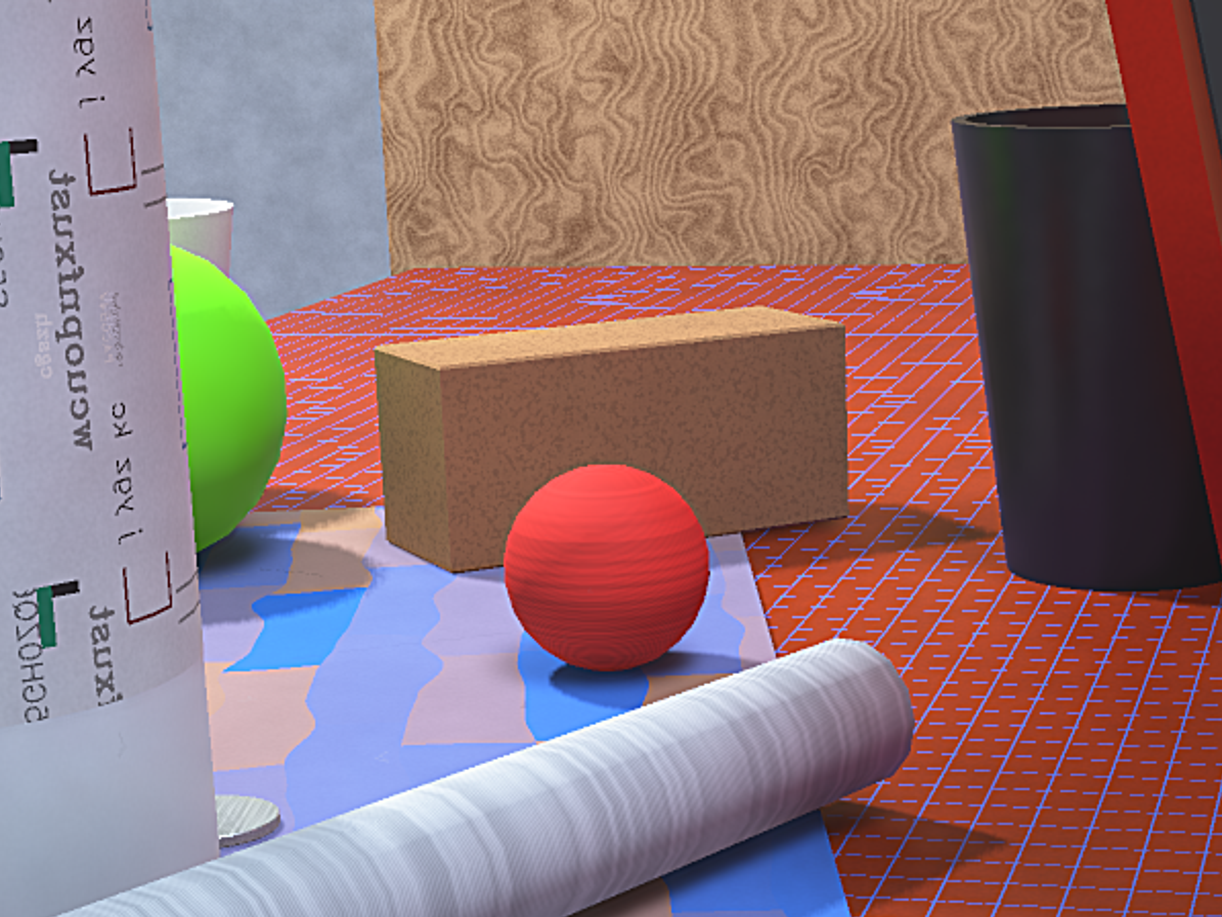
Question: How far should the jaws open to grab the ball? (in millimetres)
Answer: About 39 millimetres.

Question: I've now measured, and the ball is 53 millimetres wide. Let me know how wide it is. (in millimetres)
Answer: 53 millimetres.

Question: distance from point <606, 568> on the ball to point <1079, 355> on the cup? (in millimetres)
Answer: About 170 millimetres.

